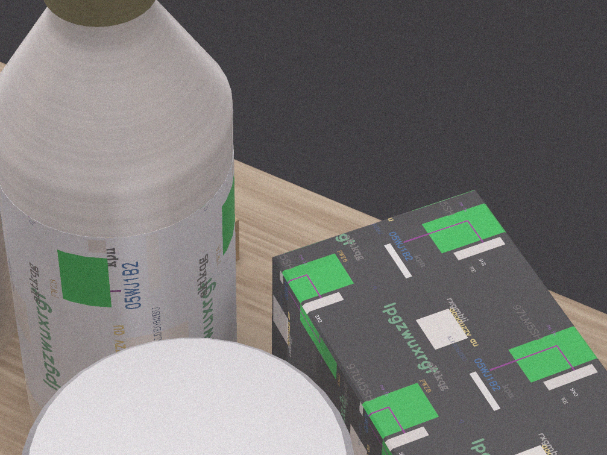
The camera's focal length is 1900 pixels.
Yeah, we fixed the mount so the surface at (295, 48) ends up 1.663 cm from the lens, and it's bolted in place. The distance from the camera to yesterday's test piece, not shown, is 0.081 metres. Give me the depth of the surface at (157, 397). approx. 0.432 metres
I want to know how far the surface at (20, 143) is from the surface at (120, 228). approx. 0.035 metres
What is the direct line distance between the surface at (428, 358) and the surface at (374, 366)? approx. 0.016 metres
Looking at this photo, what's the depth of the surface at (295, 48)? About 1.663 metres, going by the photo. Is 1.663 cm a typo?
